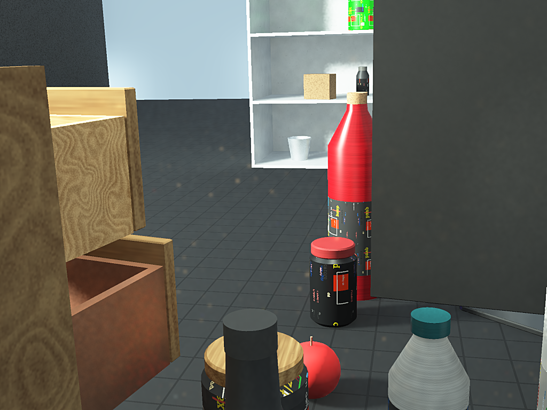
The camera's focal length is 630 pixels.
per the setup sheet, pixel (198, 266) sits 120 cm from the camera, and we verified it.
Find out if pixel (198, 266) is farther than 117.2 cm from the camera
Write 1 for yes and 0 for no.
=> 1
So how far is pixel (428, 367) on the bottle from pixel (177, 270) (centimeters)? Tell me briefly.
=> Straight line: 74.6 cm.
